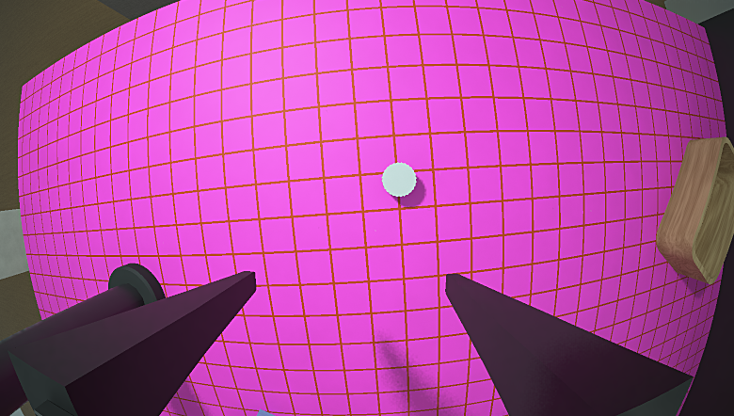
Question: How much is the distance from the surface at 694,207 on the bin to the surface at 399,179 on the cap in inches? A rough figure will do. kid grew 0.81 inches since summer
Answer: Around 14 inches, point to point.

